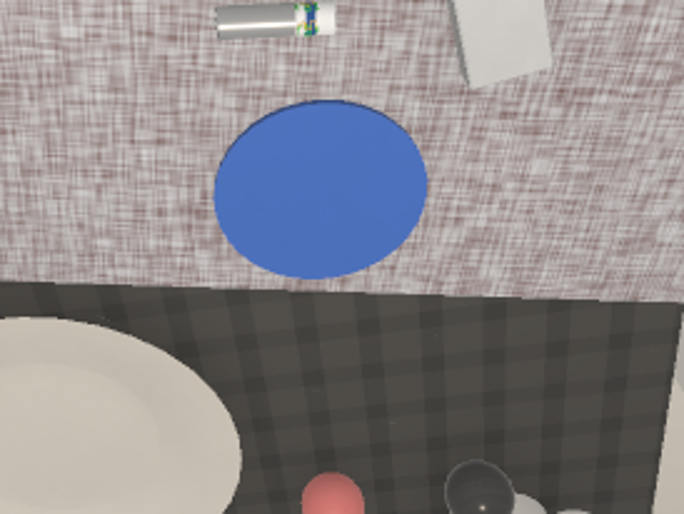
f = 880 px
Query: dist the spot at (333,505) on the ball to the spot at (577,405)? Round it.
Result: I get 0.15m.
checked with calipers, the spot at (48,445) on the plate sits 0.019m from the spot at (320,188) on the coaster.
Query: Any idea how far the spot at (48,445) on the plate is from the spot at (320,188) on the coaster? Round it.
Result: Roughly 0.24m. The 0.019m figure must have the wrong number or unit.
